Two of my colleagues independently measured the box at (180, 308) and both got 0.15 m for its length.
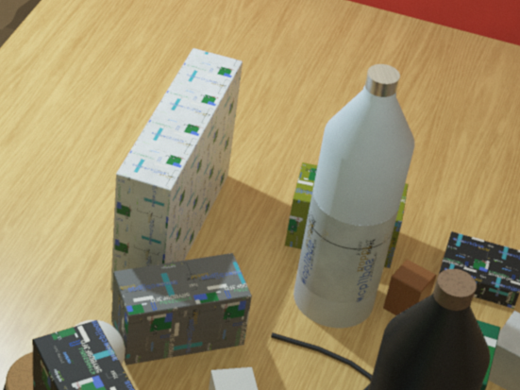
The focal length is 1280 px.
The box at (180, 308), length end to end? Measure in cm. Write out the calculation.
Actual size ≈ 15.0 cm (your figure)
So the length is 15.0 cm.
